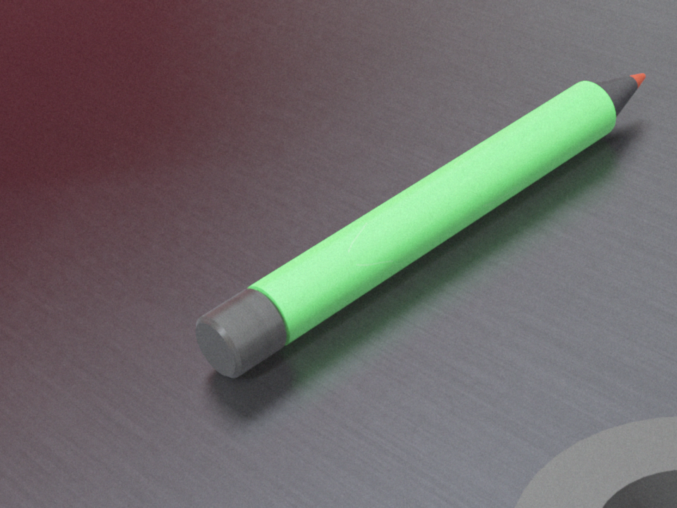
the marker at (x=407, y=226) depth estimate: 343 millimeters
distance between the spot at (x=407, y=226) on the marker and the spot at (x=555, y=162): 49 millimeters
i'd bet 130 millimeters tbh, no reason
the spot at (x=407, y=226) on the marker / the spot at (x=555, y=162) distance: 49 millimeters
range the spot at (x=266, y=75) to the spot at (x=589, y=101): 107 millimeters
